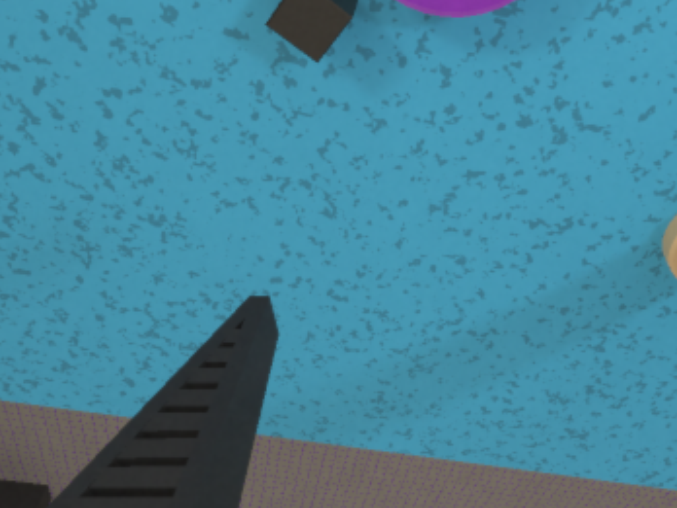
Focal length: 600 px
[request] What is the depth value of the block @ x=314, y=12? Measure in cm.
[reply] 34.4
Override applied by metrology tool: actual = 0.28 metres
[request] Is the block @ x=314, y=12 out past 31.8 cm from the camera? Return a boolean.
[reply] False
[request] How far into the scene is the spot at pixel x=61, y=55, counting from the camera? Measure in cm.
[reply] 34.8
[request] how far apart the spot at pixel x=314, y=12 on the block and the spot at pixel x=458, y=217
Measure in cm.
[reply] 16.5
